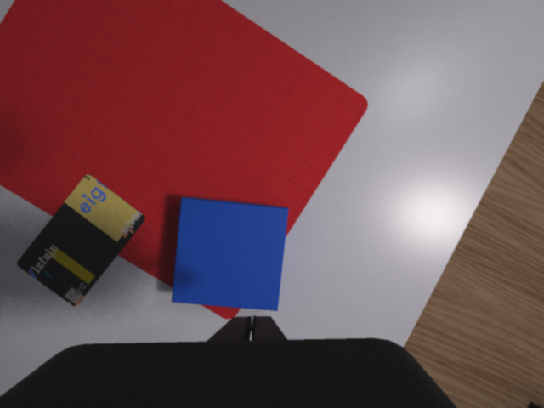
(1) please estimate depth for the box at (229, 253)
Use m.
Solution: Close to 0.219 m.
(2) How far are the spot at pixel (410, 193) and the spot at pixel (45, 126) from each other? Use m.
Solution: About 0.278 m.
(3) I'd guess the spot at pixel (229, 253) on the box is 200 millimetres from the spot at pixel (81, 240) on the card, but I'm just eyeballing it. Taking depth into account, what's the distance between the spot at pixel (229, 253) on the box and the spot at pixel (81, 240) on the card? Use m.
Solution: roughly 0.114 m
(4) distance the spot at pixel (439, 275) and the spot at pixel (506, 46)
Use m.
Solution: They're about 0.186 m apart.
